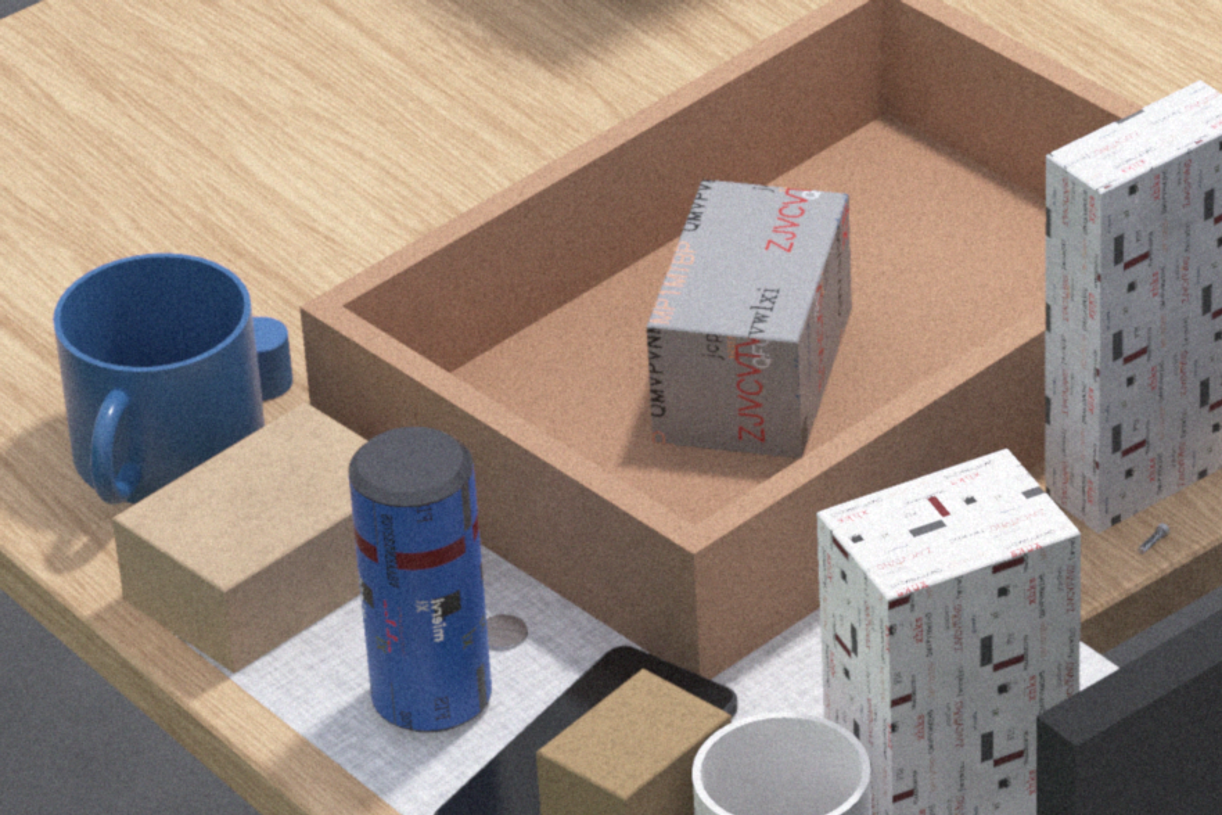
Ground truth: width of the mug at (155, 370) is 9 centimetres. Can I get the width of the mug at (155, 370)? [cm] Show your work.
True span ≈ 9.0 cm (as stated)
So the width is 9.0 cm.
